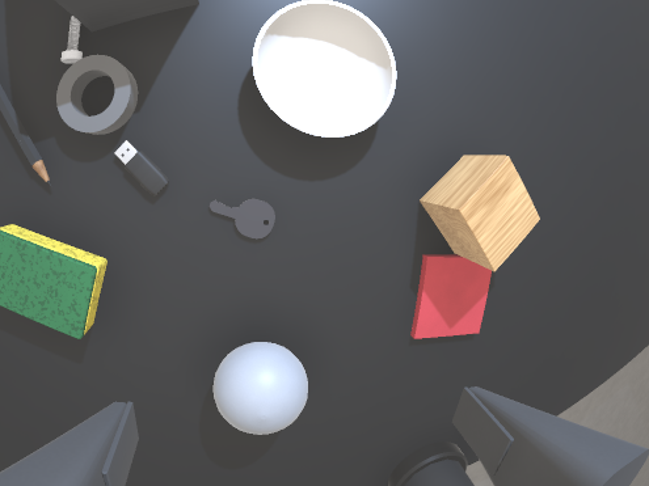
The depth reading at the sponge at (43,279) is 19.4 cm.
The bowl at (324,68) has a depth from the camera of 23.5 cm.
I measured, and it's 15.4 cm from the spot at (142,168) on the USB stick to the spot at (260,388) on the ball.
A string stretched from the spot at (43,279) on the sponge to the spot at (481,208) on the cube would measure 28.2 cm.
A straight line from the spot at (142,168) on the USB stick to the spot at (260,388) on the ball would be 15.4 cm long.
